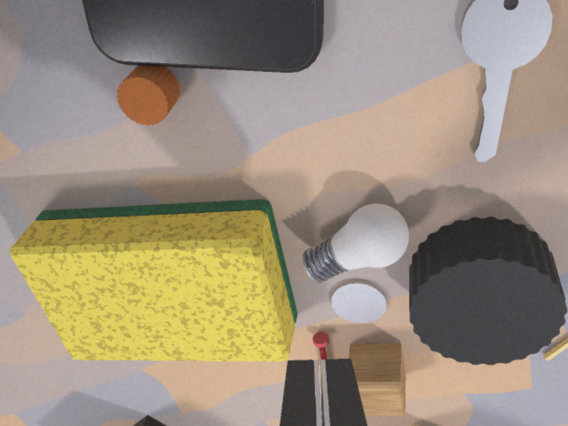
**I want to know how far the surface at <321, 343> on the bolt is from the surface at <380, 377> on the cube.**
Approx. 2.9cm

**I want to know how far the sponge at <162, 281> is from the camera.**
Approx. 21.8cm

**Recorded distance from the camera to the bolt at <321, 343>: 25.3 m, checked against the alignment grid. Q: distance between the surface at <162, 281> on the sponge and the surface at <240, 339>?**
Approx. 3.9cm

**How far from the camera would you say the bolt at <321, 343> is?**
That 25.3 m doesn't fit this picture. I'd estimate 25.3cm.

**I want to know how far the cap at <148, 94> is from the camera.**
Approx. 18.8cm

